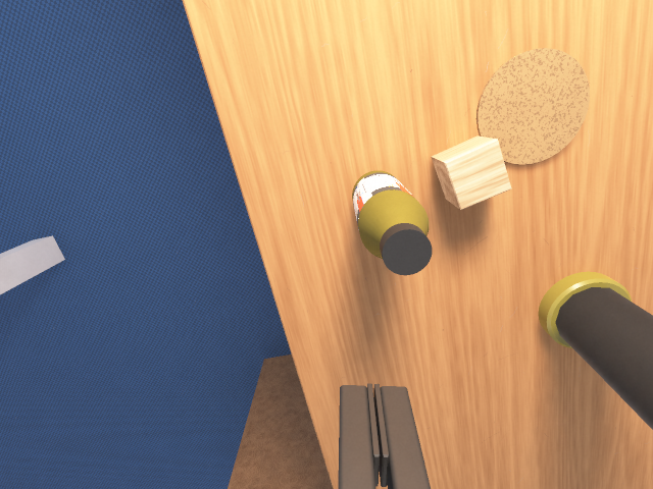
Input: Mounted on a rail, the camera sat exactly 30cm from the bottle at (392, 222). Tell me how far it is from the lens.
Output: The range from the camera to the bottle at (392, 222) is 30cm.
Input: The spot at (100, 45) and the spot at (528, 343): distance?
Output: A string stretched from the spot at (100, 45) to the spot at (528, 343) would measure 194.5cm.
